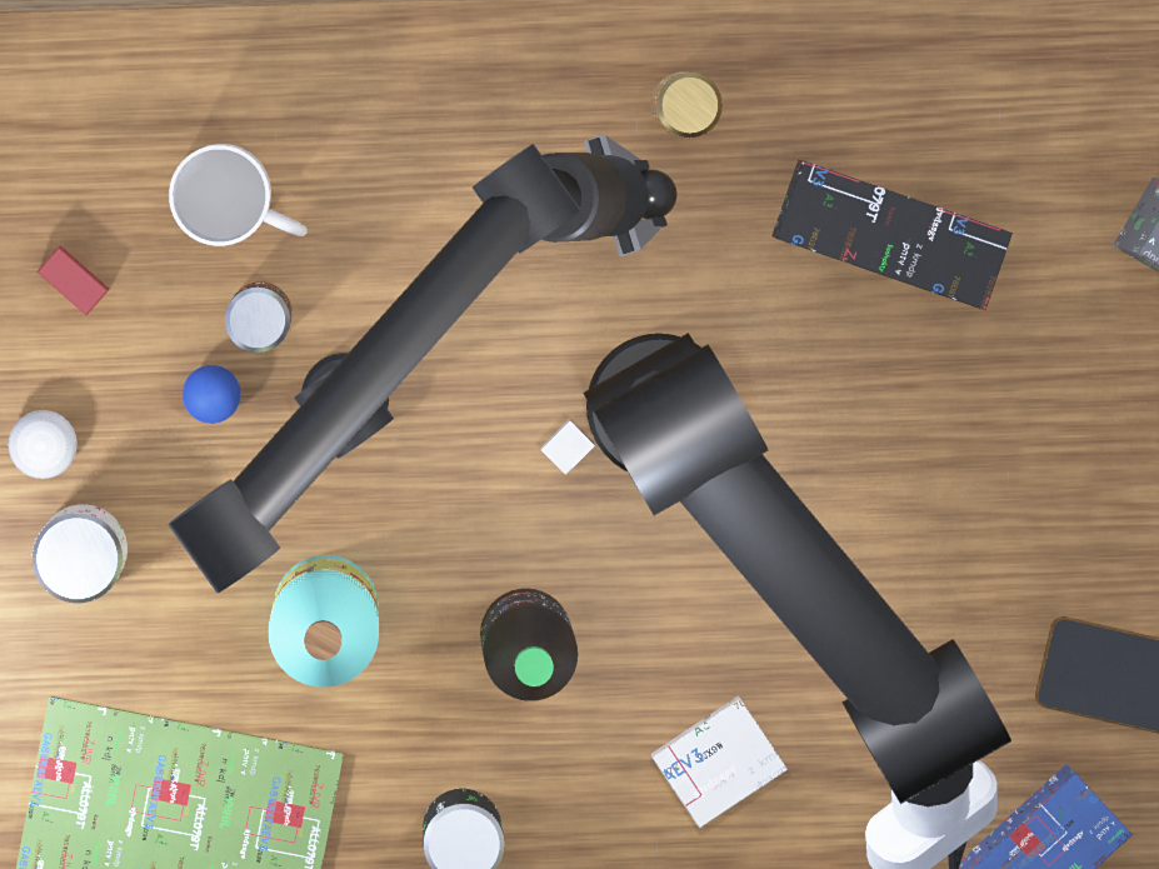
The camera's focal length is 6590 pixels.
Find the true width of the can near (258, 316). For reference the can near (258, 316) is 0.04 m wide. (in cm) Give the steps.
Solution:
Physical span ≈ 4.0 cm (from the question)
There's nothing to calculate: the width is 4.0 cm.
